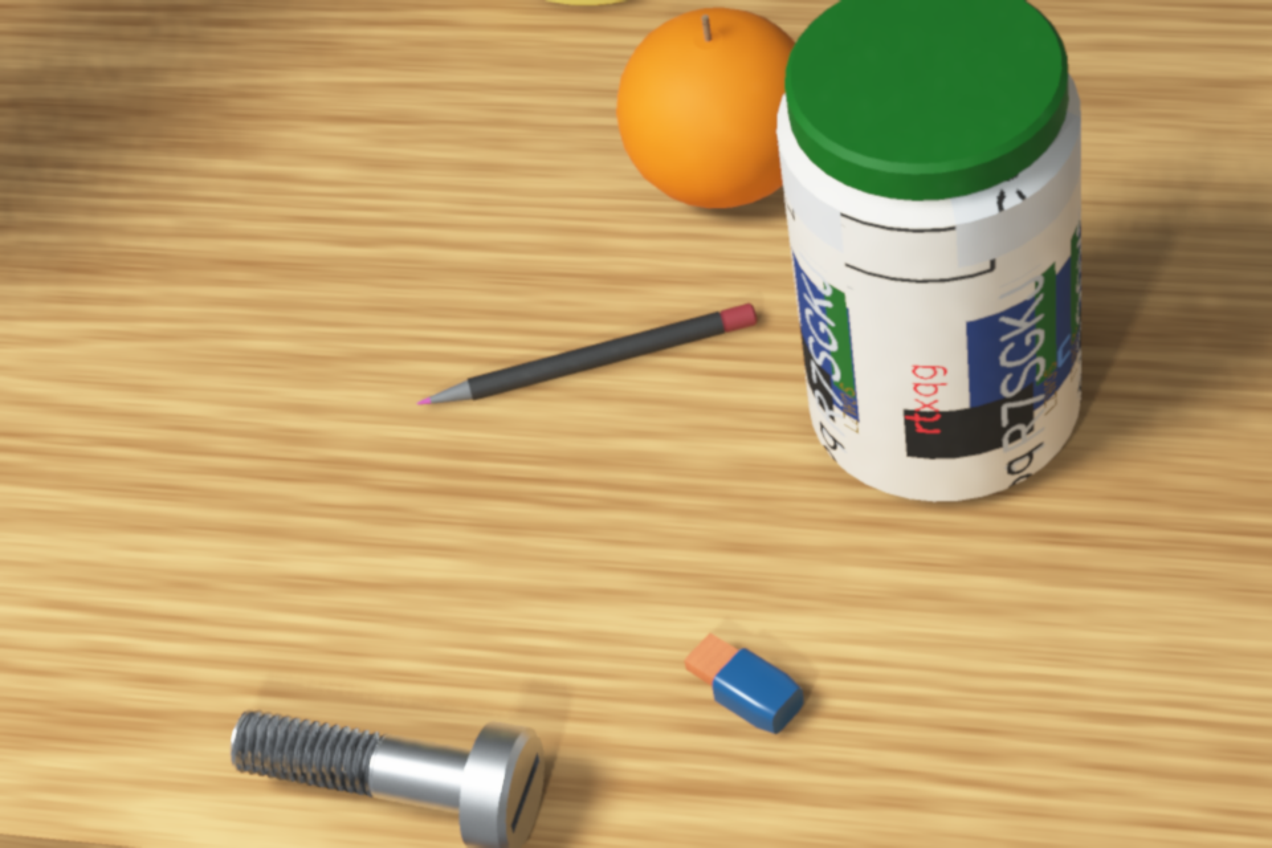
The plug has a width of 1.9 cm.
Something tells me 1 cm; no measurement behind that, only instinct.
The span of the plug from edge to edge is 1.9 cm.
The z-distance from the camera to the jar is 79.2 cm.
